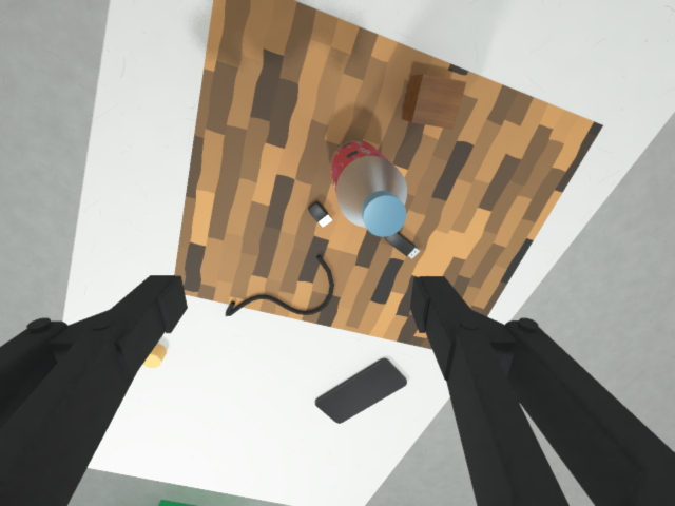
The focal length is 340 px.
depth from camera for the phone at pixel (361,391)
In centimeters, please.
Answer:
53.7
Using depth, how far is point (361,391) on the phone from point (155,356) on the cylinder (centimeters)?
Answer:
30.7
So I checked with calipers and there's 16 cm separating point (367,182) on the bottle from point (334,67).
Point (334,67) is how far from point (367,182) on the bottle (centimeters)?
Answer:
16
